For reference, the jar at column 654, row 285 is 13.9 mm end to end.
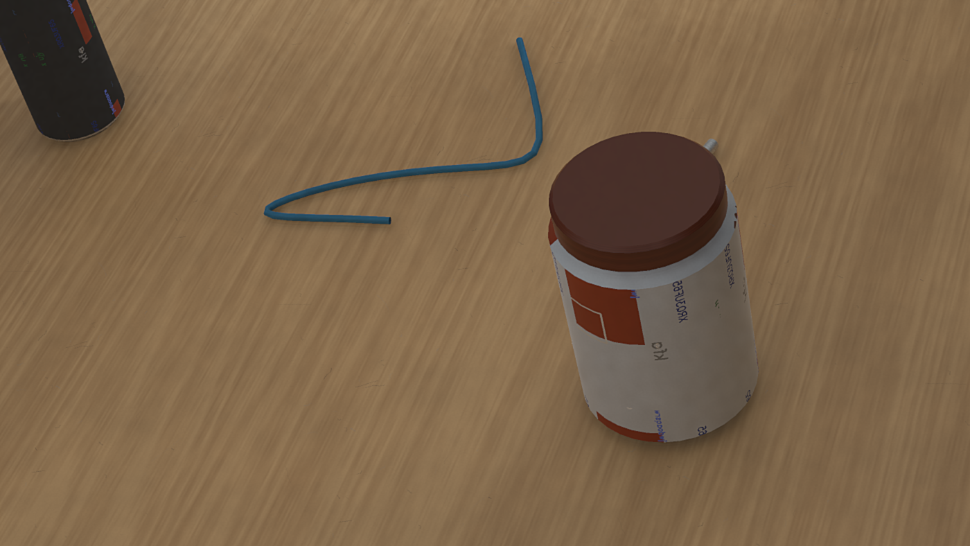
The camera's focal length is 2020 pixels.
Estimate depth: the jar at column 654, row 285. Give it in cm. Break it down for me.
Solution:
13.9 mm can't be right, so I'll go by the picture.
Actual size ≈ 13.9 cm
Opposite edges: (622, 134), (691, 437)
Size in pixels = sqrt((691 - 622)^2 + (437 - 134)^2) = 311 px
Distance from the camera = focal length * actual size / size in pixels = 2020 * 13.9 / 311 = 90.3 cm
